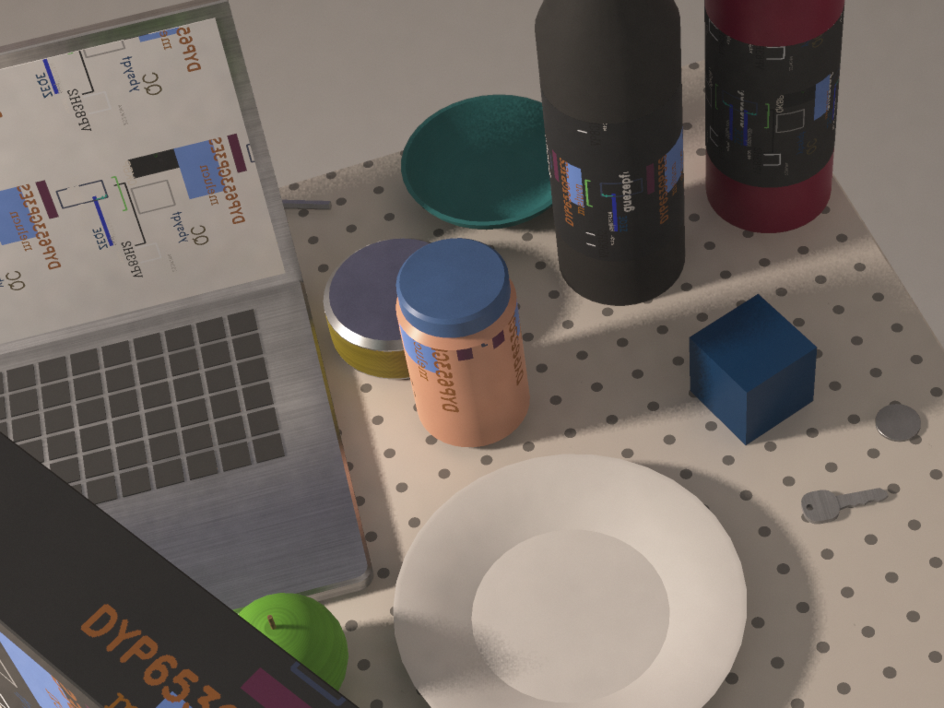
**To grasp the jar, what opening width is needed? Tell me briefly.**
62 mm, roughly.

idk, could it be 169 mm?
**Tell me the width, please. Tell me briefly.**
Looks like 62 mm.

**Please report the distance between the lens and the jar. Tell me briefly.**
It's 952 mm away.

